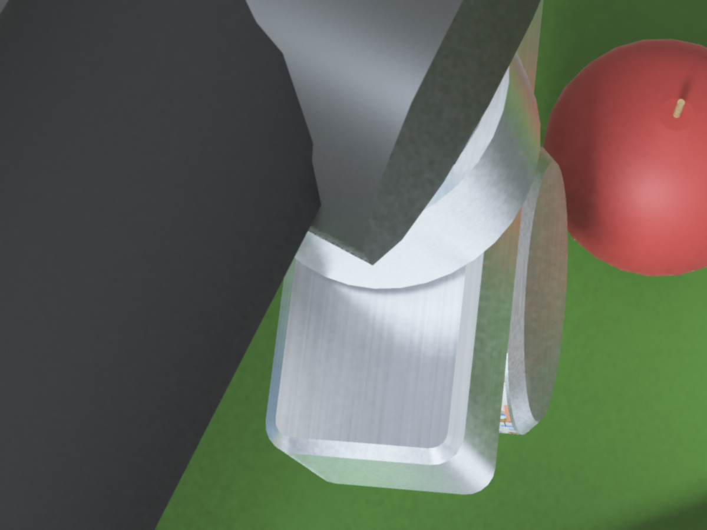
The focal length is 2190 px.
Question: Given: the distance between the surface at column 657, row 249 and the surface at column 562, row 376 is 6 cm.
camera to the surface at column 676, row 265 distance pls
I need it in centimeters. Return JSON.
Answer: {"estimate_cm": 68.4}

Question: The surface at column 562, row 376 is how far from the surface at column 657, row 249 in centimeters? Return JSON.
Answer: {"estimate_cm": 6}

